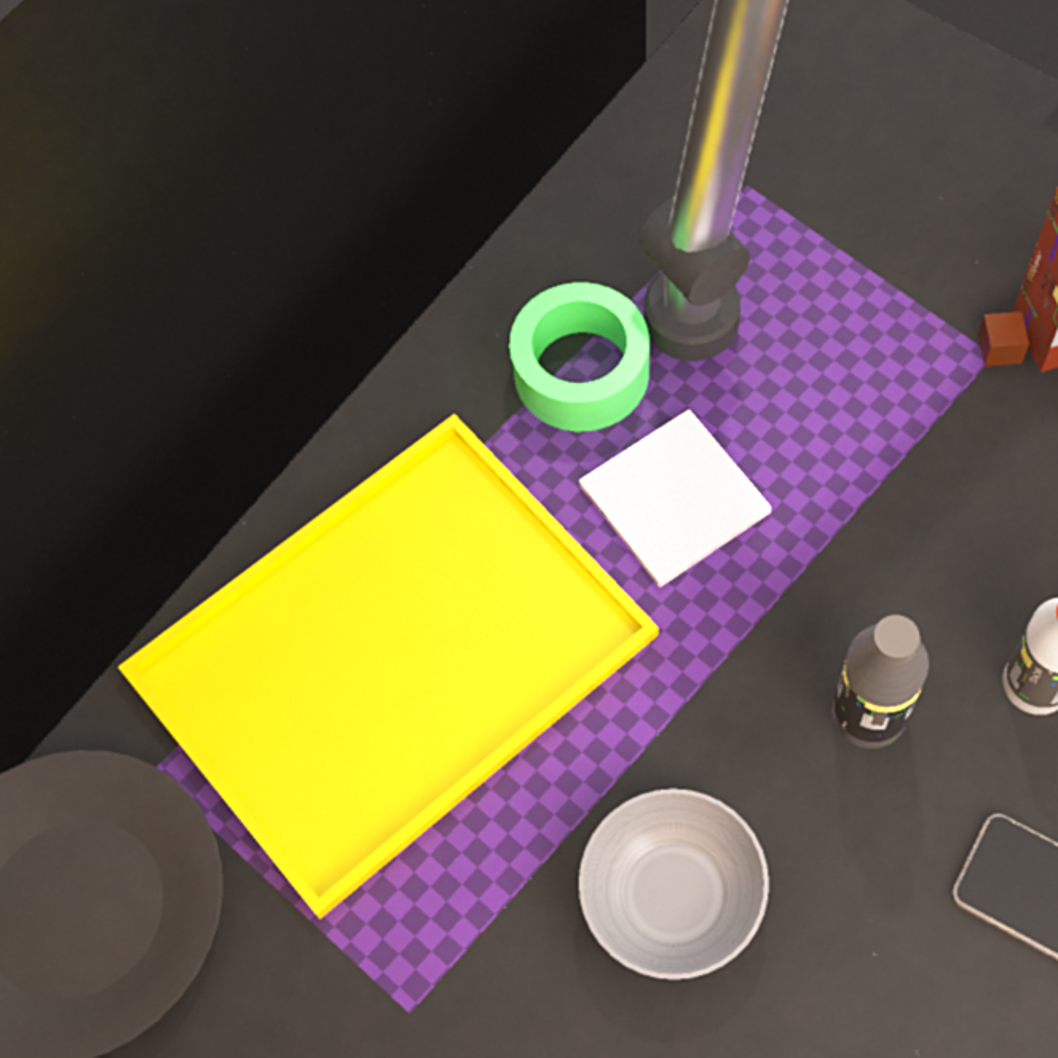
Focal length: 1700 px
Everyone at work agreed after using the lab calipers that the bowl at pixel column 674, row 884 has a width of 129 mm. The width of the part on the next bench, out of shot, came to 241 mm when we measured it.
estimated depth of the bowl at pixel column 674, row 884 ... 1200 mm.
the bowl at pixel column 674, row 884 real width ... 129 mm.
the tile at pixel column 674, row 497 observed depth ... 1326 mm.
